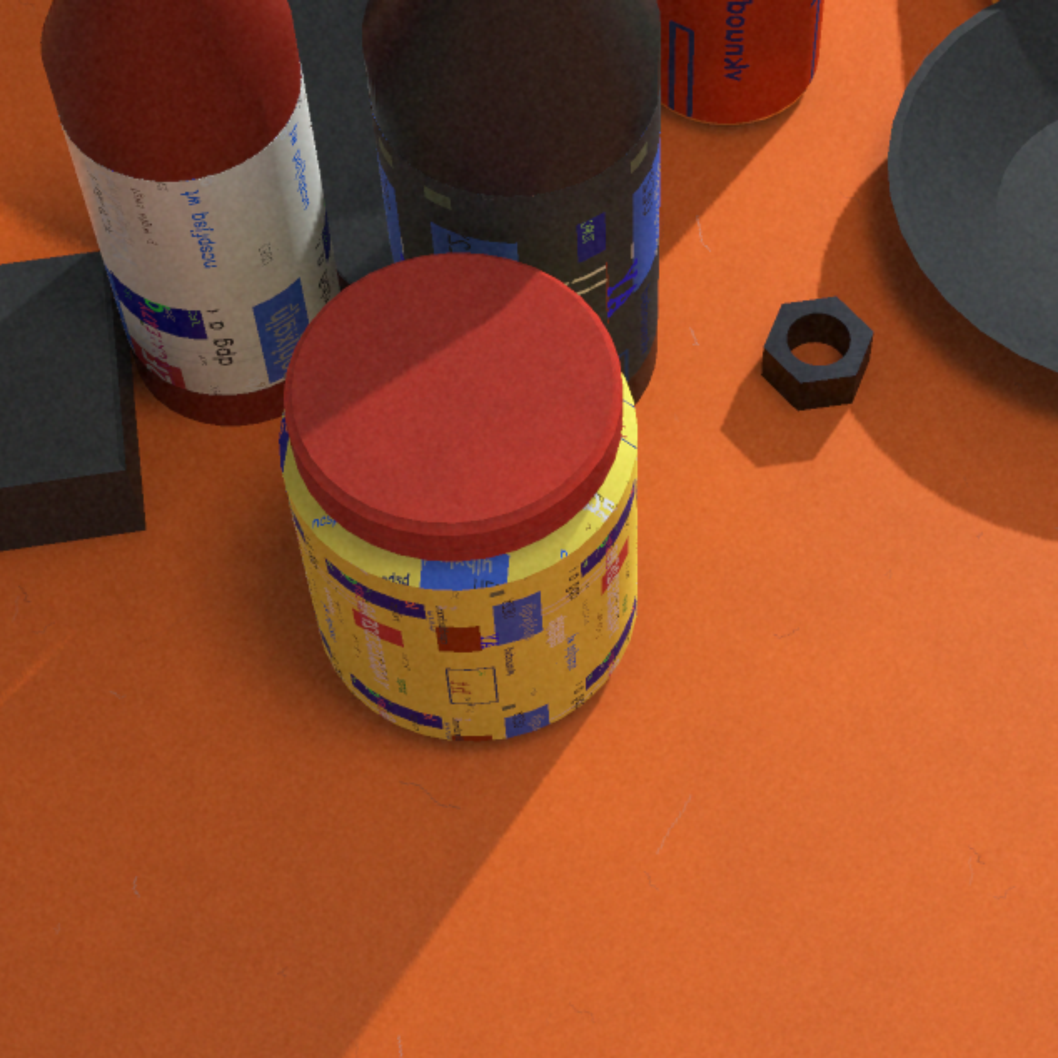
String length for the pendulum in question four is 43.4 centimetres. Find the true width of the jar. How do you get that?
Distance ~ 56.5 cm
Edge pixels: (287, 496), (636, 496)
Apparent size = 636 - 287 = 349 px
Focal length ~ 2520 px
Actual size = distance * apparent size / focal length = 56.5 * 349 / 2520 = 7.8 cm
